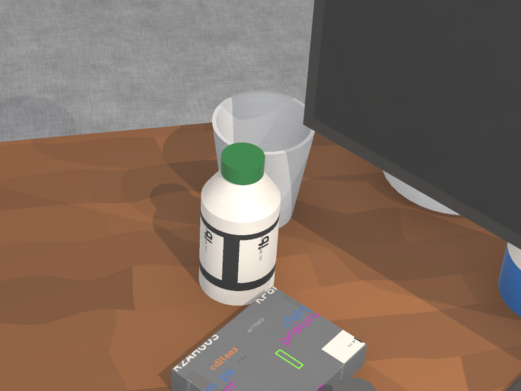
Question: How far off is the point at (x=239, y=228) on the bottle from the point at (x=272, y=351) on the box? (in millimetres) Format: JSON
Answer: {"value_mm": 87}

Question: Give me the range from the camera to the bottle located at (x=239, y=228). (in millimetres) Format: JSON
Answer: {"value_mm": 884}

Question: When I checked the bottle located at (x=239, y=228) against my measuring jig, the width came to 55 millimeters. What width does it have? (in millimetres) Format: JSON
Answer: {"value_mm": 55}

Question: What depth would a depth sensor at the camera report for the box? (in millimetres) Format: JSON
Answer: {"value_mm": 878}

